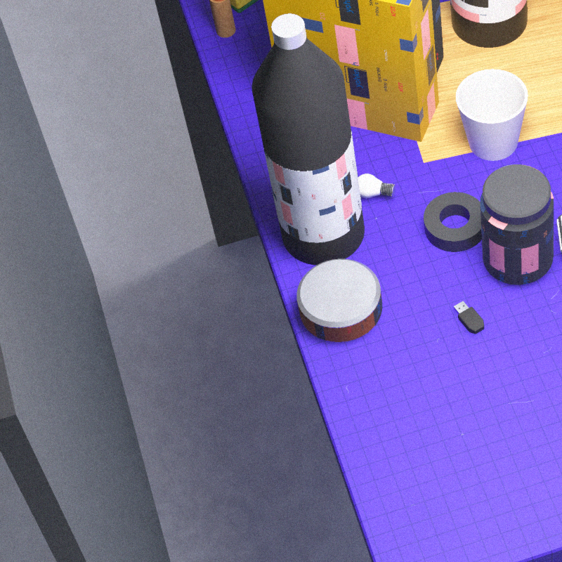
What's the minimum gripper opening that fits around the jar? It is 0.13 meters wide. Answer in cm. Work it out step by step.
True span ≈ 13.0 cm (as stated)
No estimate is needed, so the answer is 13.0 cm.
